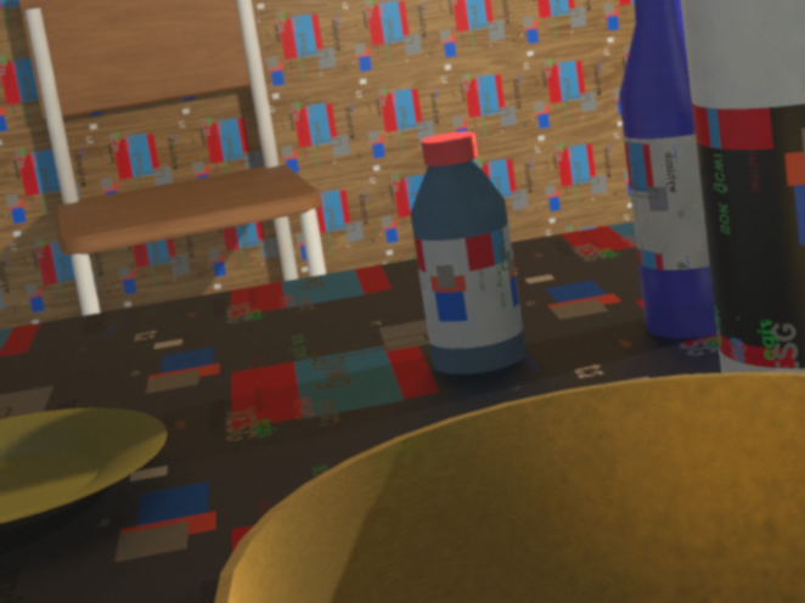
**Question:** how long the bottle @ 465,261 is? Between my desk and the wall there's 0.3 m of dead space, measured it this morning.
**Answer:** 0.133 m

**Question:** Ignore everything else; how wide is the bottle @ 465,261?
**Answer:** 0.052 m

